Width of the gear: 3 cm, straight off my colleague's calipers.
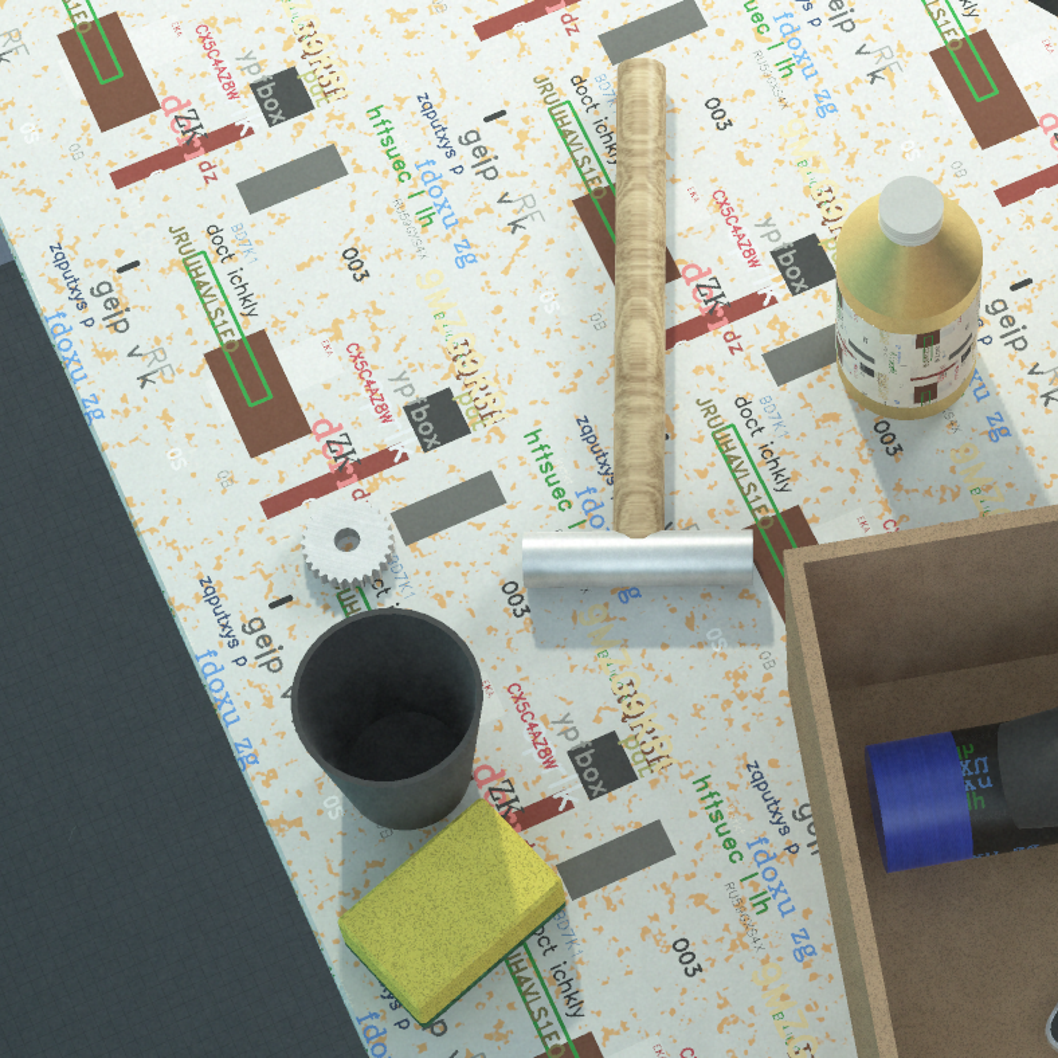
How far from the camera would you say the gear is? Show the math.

Actual span = 3.0 cm (as stated)
Opposite edges: (301, 544), (392, 544)
Span in the image = 392 - 301 = 91 px
Focal length: about 4230 px
Depth = focal length * actual span / span in the image = 4230 * 3.0 / 91 = 139.5 cm
